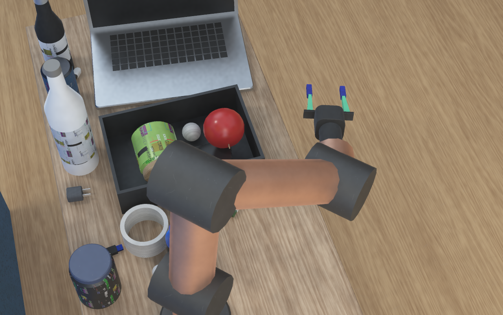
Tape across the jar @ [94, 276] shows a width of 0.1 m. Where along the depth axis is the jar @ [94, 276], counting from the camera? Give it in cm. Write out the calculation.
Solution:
Physical size = 10.0 cm, as given
Edges: (73, 285), (116, 267)
Apparent size = √((116 - 73)² + (285 - 267)²) = 47 px
Focal length ≈ 800 px
Depth = focal length · physical size / apparent size = 800 · 10.0 / 47 = 170.2 cm
